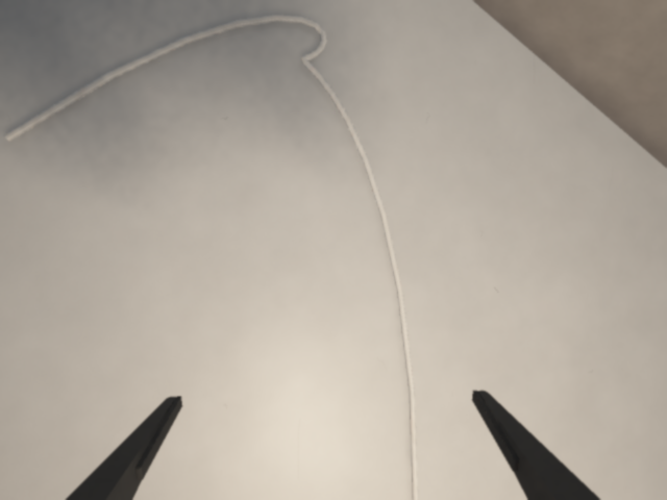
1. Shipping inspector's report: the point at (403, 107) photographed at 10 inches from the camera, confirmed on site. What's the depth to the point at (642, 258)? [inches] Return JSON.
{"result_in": 11.6}
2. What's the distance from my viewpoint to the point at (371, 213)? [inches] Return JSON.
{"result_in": 9.8}
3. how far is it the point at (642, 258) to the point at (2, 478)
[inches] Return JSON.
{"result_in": 16.8}
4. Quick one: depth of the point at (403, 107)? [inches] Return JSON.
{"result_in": 10}
